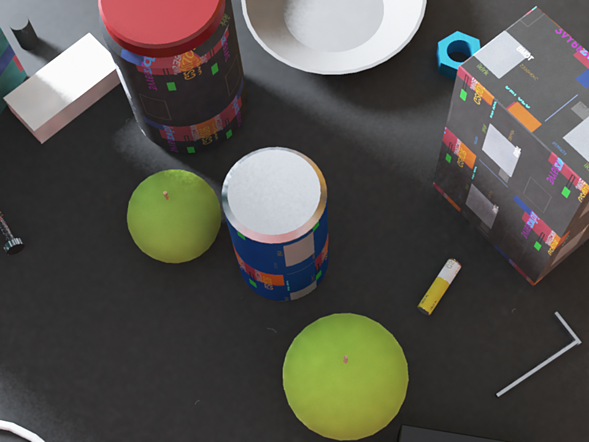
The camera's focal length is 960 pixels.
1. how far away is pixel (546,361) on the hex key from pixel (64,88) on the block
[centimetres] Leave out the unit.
41.6
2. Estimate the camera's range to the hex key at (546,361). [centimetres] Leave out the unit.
66.8
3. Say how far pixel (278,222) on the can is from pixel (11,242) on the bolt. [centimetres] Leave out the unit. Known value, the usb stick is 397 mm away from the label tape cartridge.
23.2
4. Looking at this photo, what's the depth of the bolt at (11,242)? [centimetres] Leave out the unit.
70.8
